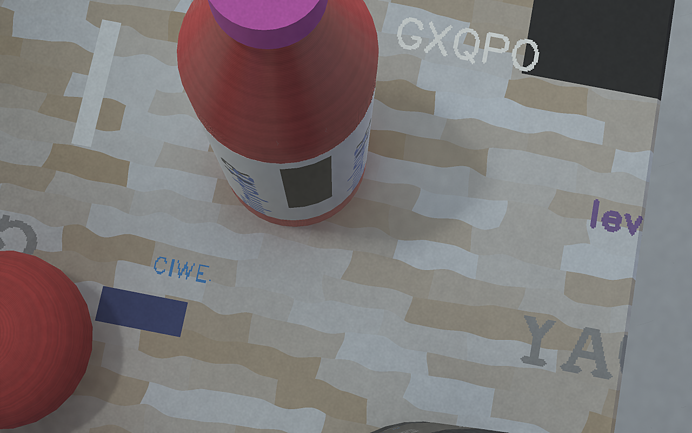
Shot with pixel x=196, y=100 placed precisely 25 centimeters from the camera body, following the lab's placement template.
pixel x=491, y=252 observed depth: 36 centimeters.
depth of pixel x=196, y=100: 25 centimeters.
